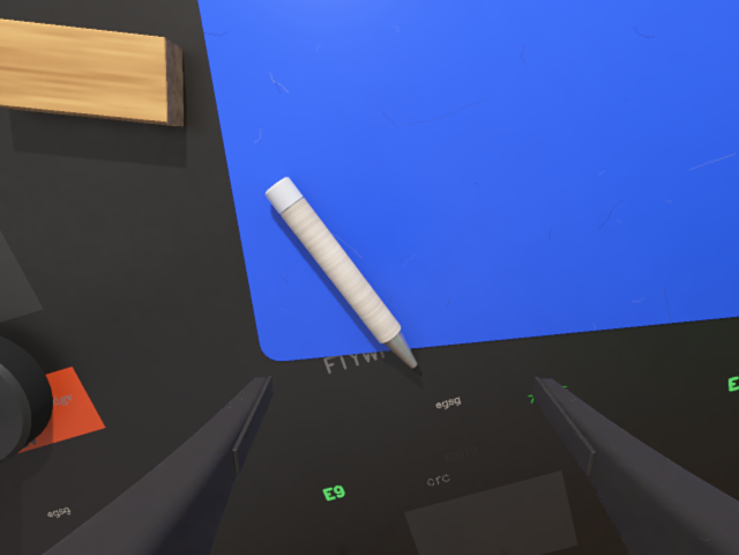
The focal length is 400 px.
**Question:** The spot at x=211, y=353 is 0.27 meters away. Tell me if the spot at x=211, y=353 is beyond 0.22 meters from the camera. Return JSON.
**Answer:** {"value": true}

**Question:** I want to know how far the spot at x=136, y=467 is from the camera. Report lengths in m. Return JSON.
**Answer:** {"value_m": 0.29}

